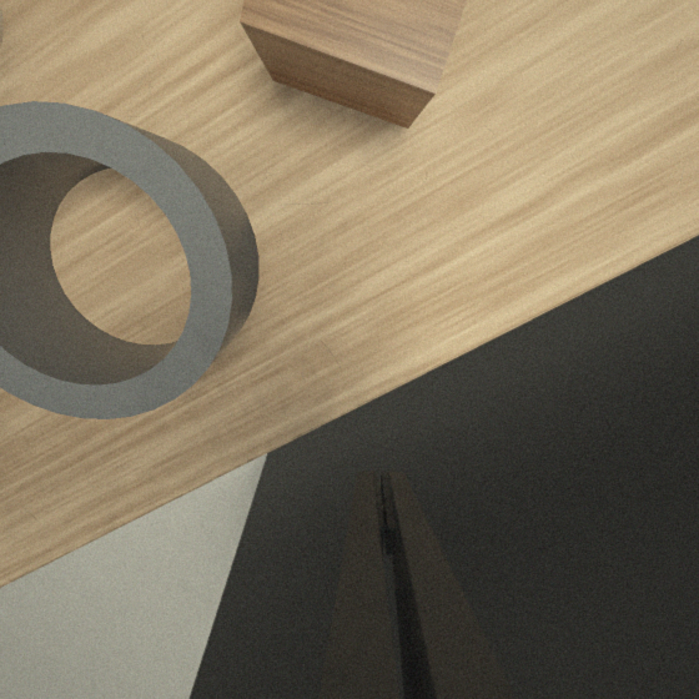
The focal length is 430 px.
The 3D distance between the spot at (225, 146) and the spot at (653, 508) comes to 451 millimetres.
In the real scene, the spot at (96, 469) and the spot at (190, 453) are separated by 49 millimetres, point to point.
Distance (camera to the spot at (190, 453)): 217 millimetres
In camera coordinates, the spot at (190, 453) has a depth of 217 millimetres.
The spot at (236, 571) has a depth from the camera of 627 millimetres.
